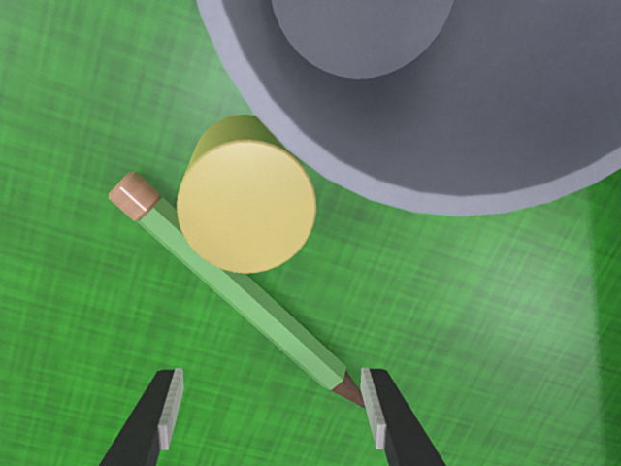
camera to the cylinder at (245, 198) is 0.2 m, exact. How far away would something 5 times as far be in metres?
Going by the figure you gave, it's 1 m.

